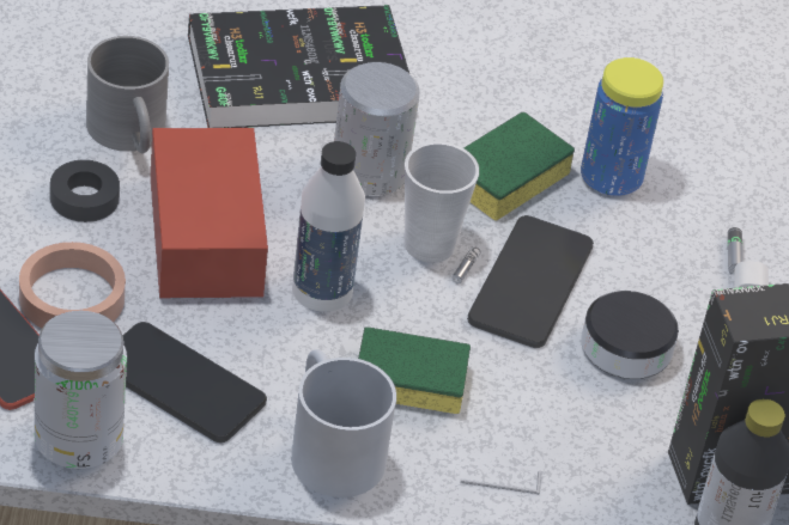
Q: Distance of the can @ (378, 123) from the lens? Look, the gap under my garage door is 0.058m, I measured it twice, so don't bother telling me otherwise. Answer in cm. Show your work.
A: Real size: about 7.1 cm
Opposite edges: (337, 124), (413, 133)
Apparent size = sqrt((413 - 337)^2 + (133 - 124)^2) = 77 px
Focal length: about 2630 px
Depth = focal length * real size / apparent size = 2630 * 7.1 / 77 = 242.5 cm
